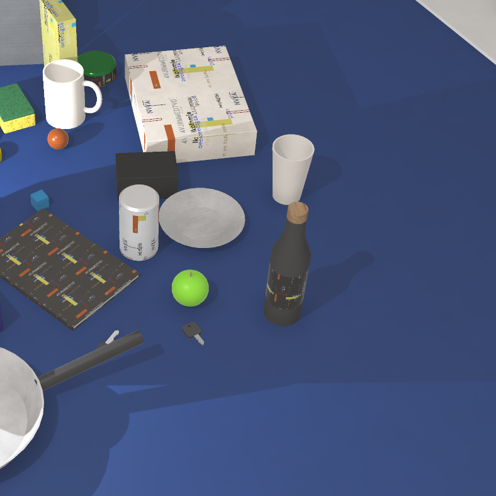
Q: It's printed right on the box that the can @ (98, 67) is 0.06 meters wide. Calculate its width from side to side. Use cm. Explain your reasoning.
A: Real size ≈ 6.0 cm, as given
No estimate is needed, so the answer is 6.0 cm.
